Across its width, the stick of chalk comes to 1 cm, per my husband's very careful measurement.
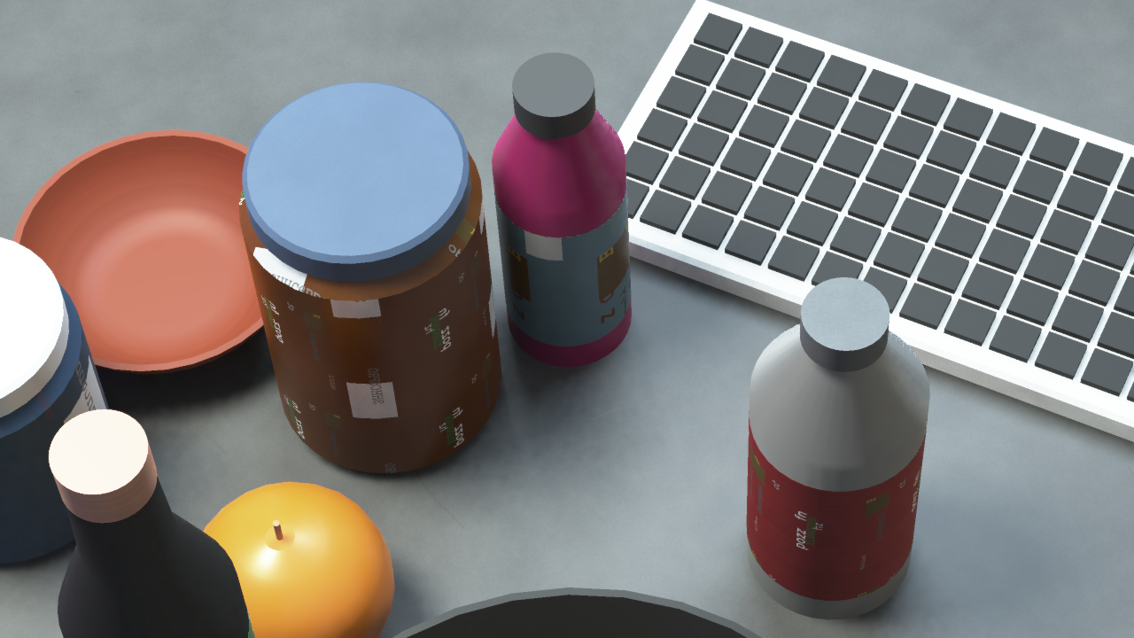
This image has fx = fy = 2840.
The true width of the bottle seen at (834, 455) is 6.1 cm.
